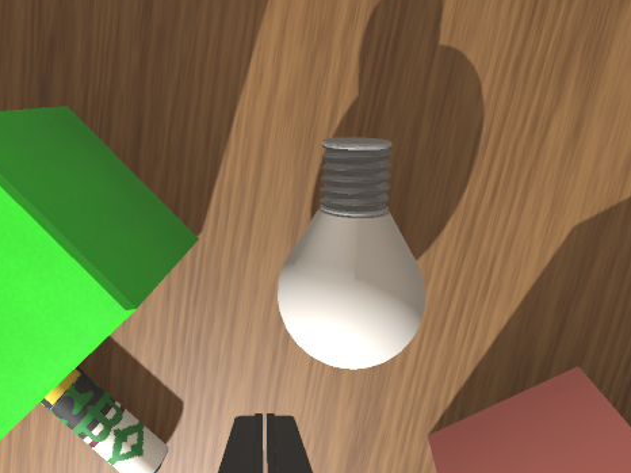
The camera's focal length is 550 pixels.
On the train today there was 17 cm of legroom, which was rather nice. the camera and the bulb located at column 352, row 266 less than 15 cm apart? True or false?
true
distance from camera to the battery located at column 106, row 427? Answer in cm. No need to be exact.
About 16 cm from the camera.
